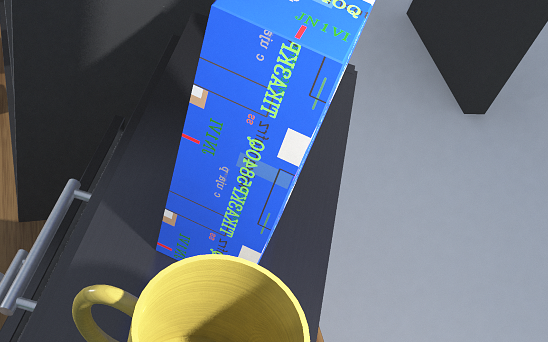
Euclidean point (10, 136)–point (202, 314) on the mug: 72.4 cm.
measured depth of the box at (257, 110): 35.5 cm.
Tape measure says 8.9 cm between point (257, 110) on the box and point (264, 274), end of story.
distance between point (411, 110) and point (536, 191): 53.1 cm.
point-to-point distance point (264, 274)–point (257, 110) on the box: 8.9 cm.
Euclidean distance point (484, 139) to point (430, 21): 58.3 cm.
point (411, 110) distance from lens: 250.2 cm.
